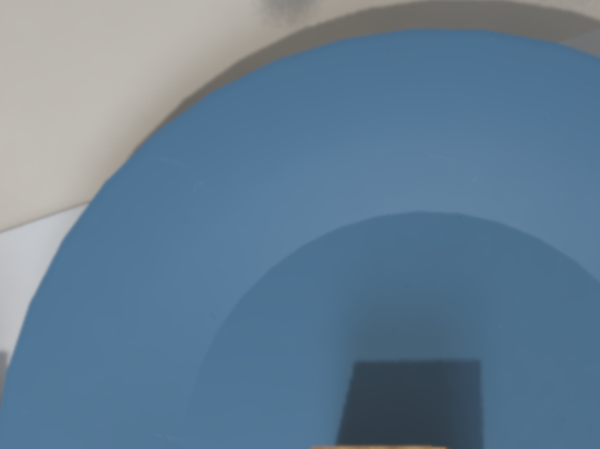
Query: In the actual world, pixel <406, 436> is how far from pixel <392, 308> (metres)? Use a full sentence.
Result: The distance from pixel <406, 436> to pixel <392, 308> is 0.037 metres.
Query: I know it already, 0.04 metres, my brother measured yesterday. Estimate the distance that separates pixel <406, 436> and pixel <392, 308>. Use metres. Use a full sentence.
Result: Pixel <406, 436> and pixel <392, 308> are 0.04 metres apart.
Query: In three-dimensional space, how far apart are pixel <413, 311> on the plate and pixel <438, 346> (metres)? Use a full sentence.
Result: As the crow flies, pixel <413, 311> on the plate to pixel <438, 346> is 0.013 metres.
